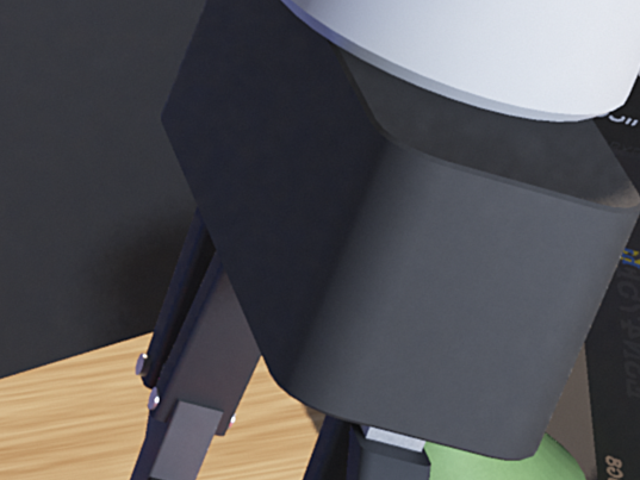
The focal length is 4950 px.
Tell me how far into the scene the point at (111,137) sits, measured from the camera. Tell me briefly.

The camera is 124.6 cm from the point at (111,137).

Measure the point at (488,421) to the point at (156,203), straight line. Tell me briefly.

I'd say 42.1 cm.

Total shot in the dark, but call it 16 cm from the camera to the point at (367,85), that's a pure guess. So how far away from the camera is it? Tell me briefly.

It's about 84.9 cm away.

